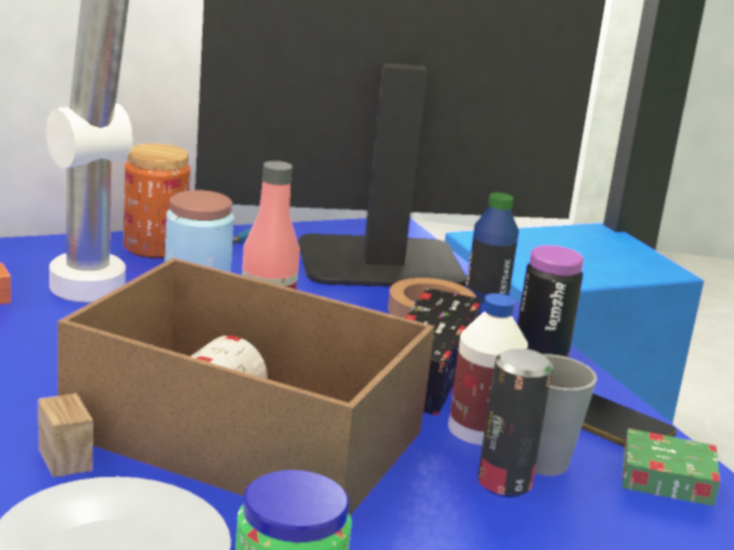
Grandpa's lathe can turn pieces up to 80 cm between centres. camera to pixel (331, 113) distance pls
155.4 cm
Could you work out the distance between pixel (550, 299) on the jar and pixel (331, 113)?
40.4 cm
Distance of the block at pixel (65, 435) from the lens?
106.6 cm
